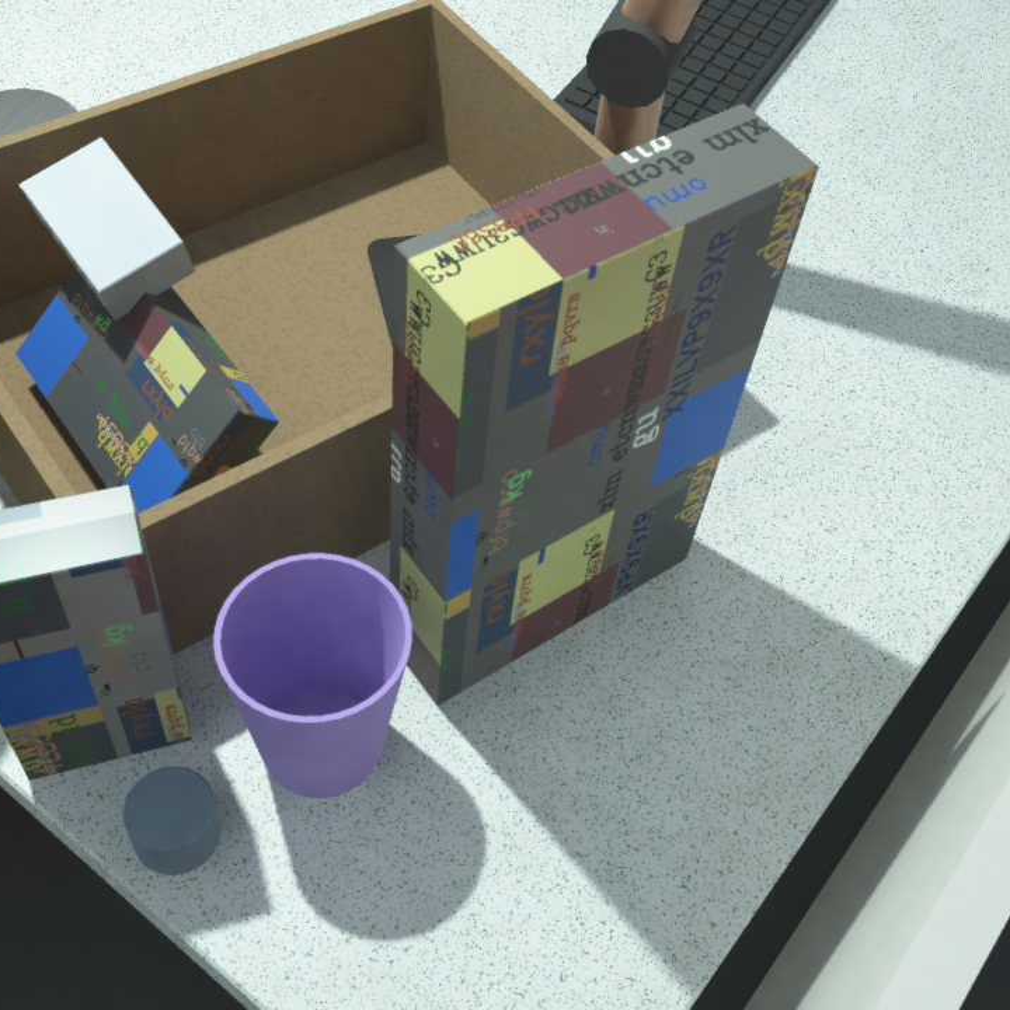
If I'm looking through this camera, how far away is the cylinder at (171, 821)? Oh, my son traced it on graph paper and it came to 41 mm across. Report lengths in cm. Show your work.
Physical size = 4.1 cm (as stated)
Endpoints: (129, 835), (214, 806)
Apparent size = sqrt((214 - 129)^2 + (835 - 806)^2) = 90 px
Focal length ≈ 1300 px
Distance = focal length * physical size / apparent size = 1300 * 4.1 / 90 = 59.2 cm
